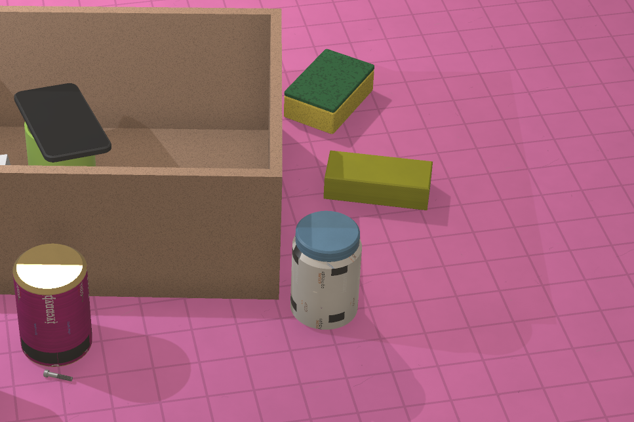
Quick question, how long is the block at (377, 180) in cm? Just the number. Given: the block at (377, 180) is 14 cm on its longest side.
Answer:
14
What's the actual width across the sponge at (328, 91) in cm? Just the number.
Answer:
9
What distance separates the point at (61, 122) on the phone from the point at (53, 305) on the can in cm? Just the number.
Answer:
33
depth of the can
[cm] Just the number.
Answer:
193
